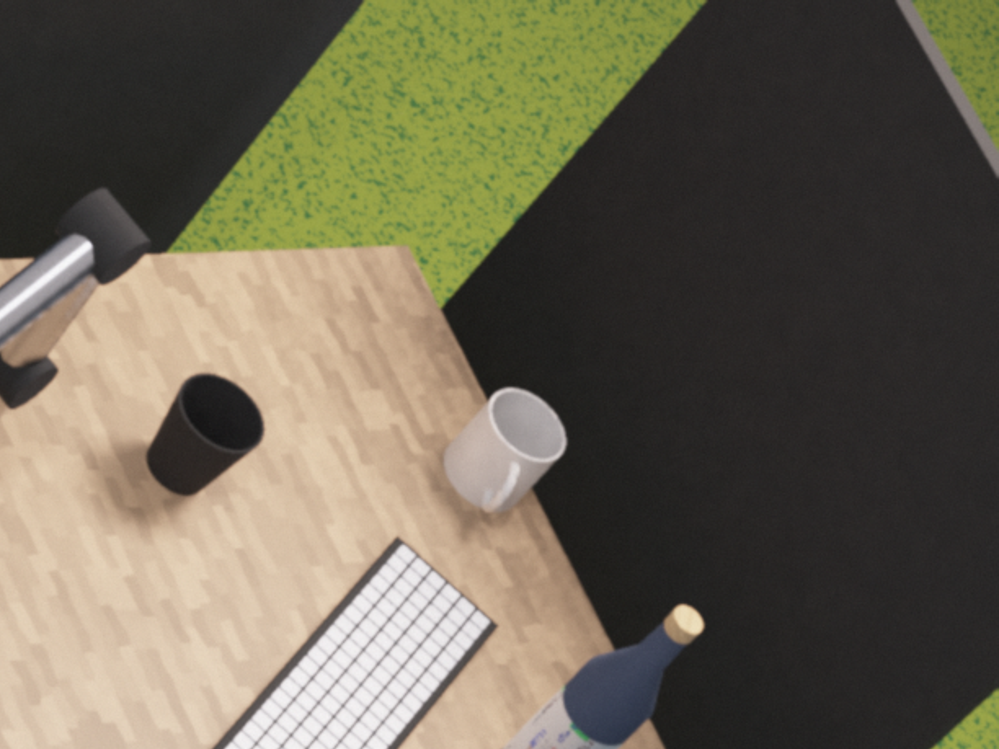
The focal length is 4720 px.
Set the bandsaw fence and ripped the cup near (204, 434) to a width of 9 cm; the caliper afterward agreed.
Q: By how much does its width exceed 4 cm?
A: 5 cm
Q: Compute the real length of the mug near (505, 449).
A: 14 cm
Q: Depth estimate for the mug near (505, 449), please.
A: 523 cm
